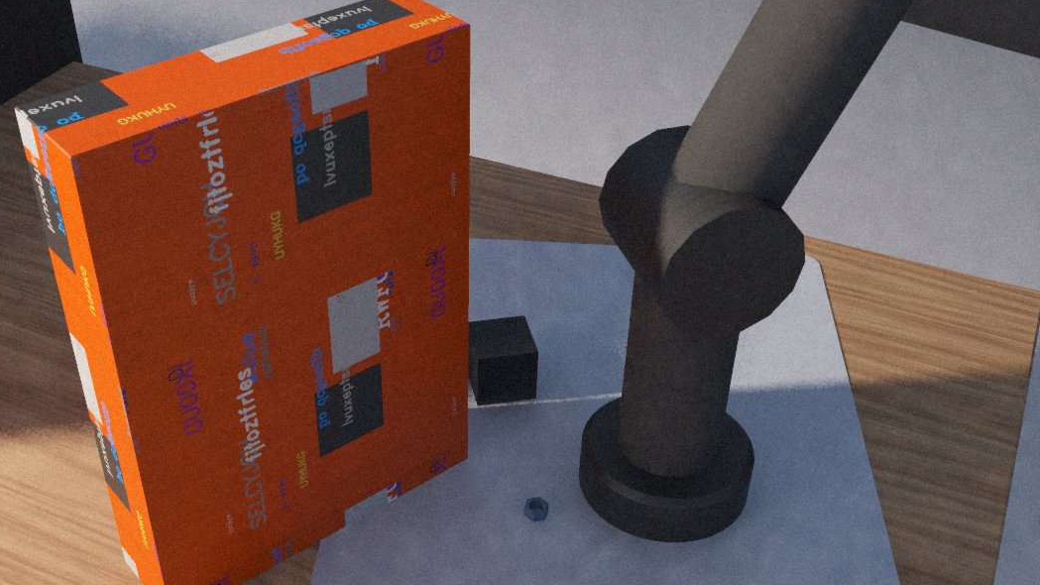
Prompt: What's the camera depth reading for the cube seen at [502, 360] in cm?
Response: 77.1 cm

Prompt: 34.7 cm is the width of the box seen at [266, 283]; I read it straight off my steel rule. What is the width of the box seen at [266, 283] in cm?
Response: 34.7 cm

